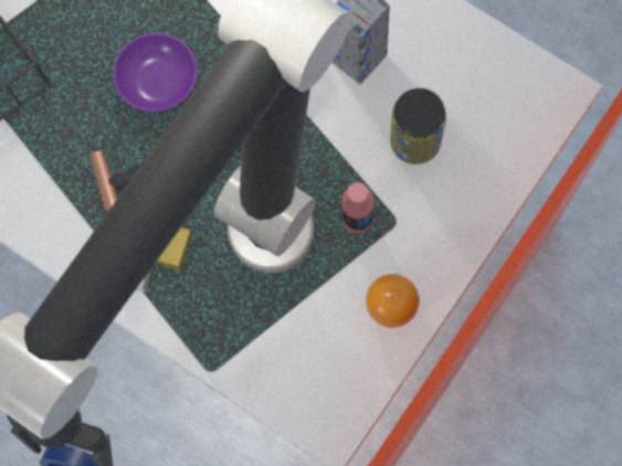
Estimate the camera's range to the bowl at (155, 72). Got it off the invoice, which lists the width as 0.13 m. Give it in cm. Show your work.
Actual span: about 13.0 cm (given)
Endpoints: (114, 72), (196, 72)
Apparent span = 196 - 114 = 82 px
Focal length: about 1180 px
Depth = focal length * actual span / apparent span = 1180 * 13.0 / 82 = 187.1 cm
